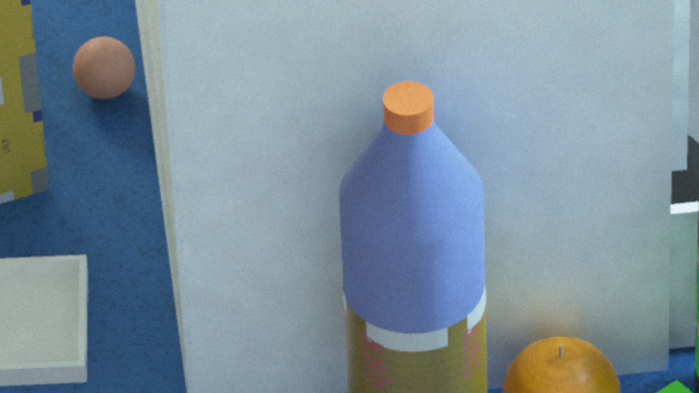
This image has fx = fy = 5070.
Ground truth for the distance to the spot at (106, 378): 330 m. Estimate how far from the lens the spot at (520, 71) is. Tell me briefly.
About 310 cm.
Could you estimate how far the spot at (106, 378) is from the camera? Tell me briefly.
It looks closer to 330 cm, so I'd double-check that 330 m.
